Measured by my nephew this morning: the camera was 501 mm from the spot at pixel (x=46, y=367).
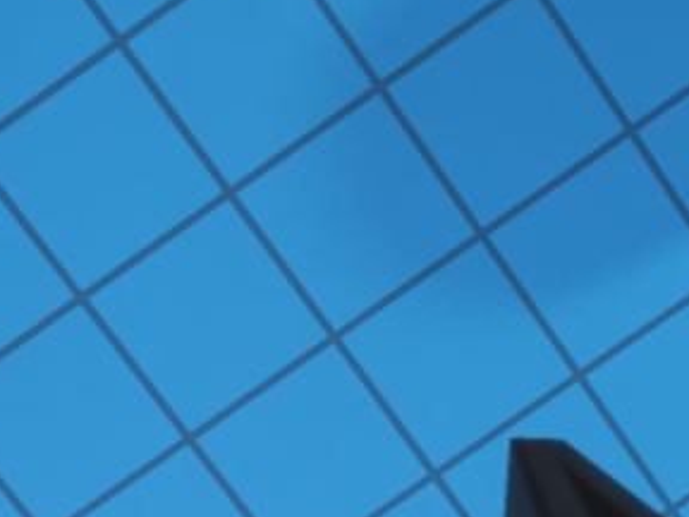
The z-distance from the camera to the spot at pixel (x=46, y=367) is 501 mm.
